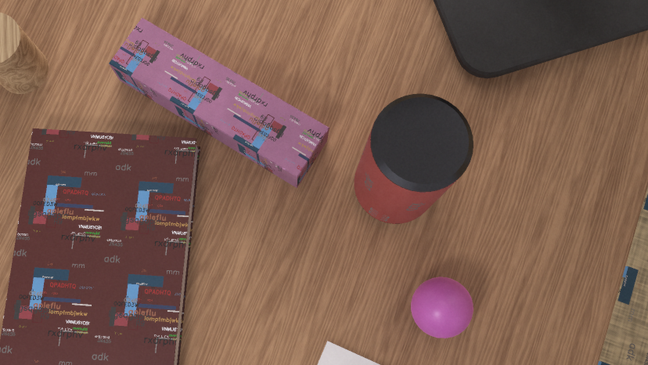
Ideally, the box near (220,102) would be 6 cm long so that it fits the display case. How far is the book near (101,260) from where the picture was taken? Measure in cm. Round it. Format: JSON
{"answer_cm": 51}

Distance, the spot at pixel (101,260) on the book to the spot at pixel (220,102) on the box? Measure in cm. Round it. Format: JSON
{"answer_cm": 15}

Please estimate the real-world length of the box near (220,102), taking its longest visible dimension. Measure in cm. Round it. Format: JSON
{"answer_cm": 18}

